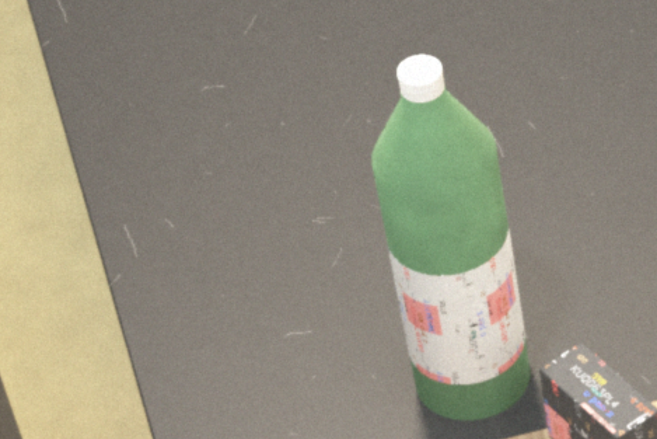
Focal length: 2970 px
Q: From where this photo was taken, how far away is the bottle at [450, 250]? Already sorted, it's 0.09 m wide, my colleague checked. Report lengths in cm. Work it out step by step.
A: True span: about 9.0 cm (given)
Edge pixels: (388, 249), (508, 226)
Span in the image = sqrt((508 - 388)^2 + (249 - 226)^2) = 122 px
Distance = focal length * true span / span in the image = 2970 * 9.0 / 122 = 219.1 cm
